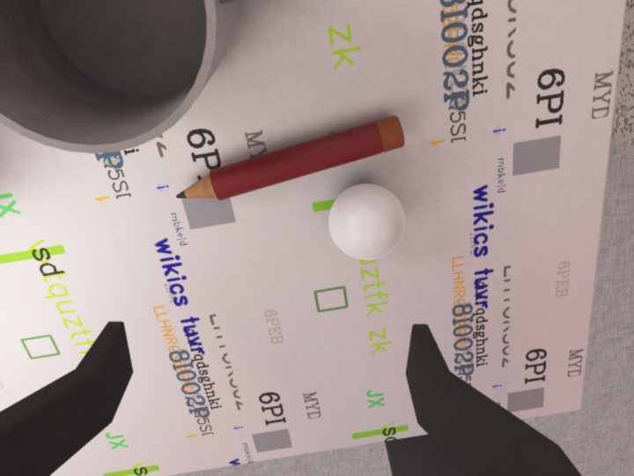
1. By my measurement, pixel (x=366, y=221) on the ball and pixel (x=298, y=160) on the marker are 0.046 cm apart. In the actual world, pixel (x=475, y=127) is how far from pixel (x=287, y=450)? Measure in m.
~0.257 m
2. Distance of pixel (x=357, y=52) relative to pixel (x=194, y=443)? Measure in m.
~0.282 m
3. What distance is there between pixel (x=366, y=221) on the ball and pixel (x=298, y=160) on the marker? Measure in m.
I think there's been a mix-up: it looks like 0.046 m, not 0.046 cm.
